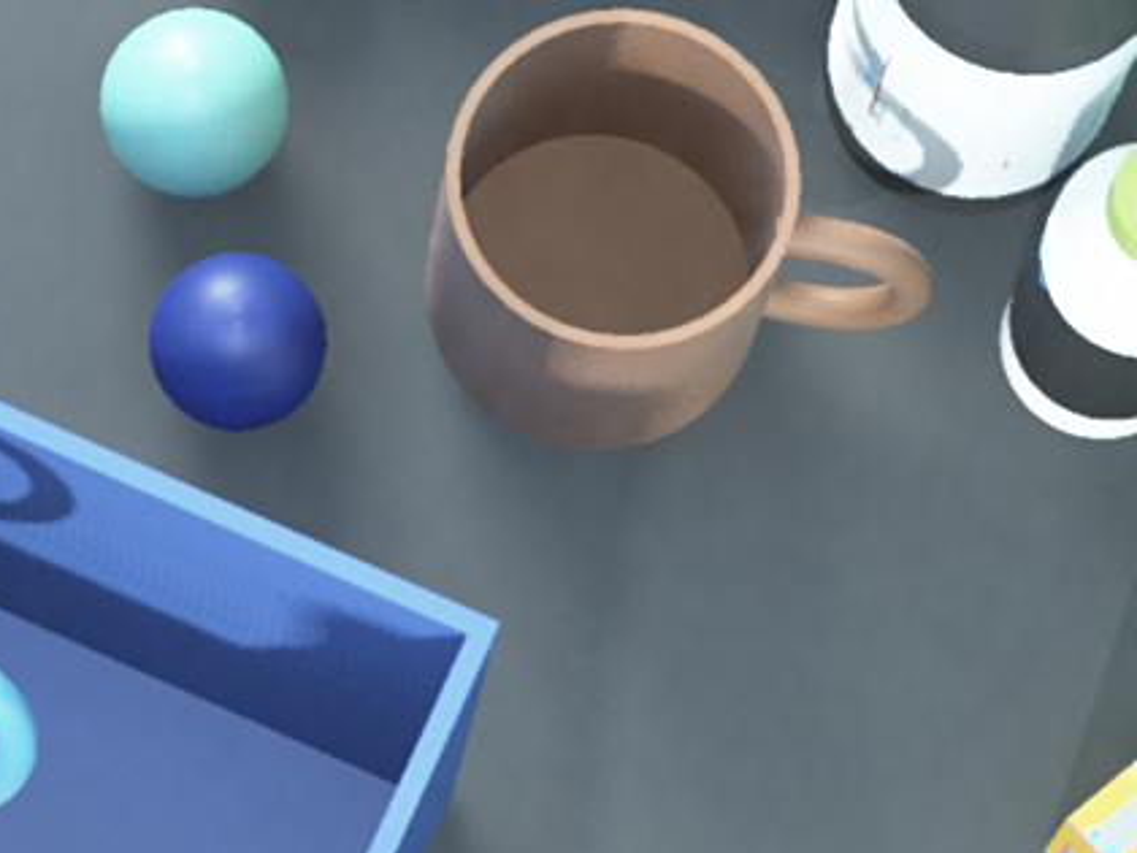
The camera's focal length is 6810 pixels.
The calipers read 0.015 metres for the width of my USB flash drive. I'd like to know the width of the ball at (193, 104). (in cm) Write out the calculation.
Distance ≈ 162.9 cm
Edges: (128, 169), (258, 39)
Apparent size = sqrt((258 - 128)^2 + (169 - 39)^2) = 184 px
True size = distance * apparent size / focal length = 162.9 * 184 / 6810 = 4.4 cm
